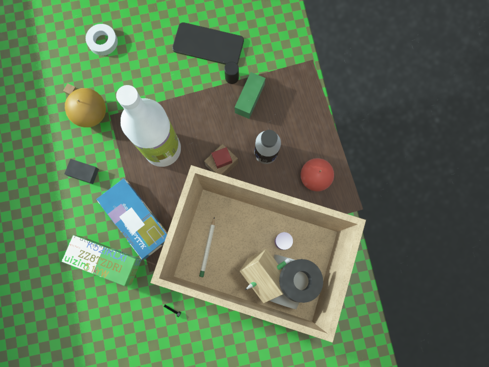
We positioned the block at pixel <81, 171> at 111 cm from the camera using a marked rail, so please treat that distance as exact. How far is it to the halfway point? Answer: 55.5 cm
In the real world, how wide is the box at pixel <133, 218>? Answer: ~8.2 cm
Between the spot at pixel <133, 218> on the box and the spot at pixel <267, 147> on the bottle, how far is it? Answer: ~35.1 cm
